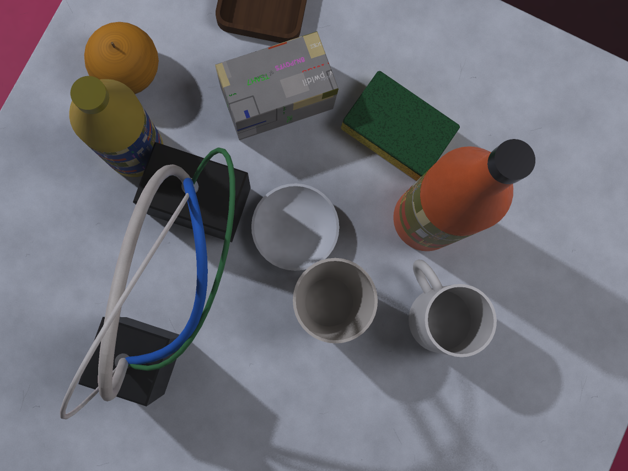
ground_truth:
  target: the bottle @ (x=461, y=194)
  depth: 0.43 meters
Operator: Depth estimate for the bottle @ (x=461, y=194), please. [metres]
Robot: 0.43
